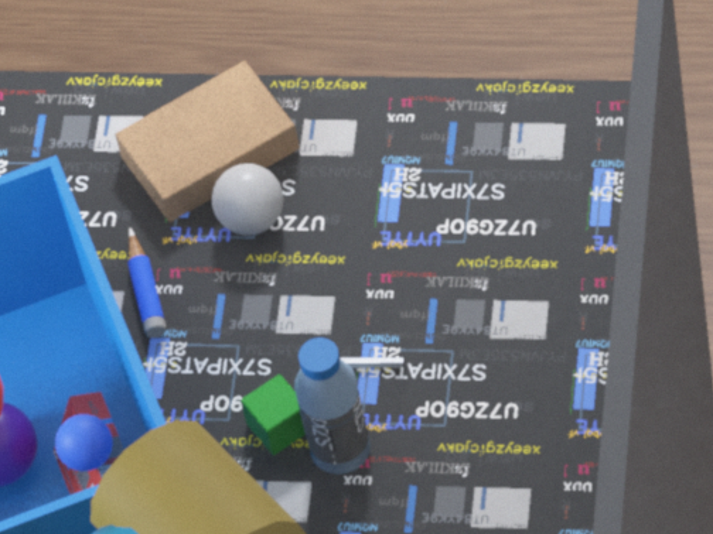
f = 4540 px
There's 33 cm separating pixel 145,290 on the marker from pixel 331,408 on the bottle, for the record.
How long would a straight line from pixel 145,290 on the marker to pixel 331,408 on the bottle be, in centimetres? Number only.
33
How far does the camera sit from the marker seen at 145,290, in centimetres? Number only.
485
